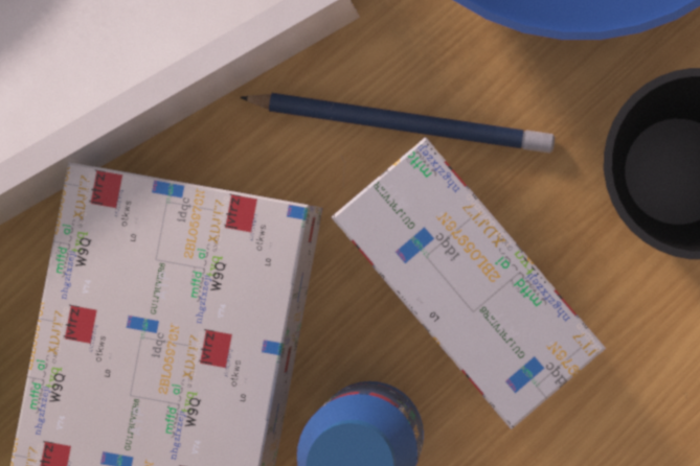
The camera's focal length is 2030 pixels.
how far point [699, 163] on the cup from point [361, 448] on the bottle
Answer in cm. 20
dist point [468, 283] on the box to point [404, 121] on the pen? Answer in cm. 18
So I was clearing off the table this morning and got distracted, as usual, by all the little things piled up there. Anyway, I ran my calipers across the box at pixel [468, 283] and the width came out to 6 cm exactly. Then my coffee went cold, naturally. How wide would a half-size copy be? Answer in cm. 3
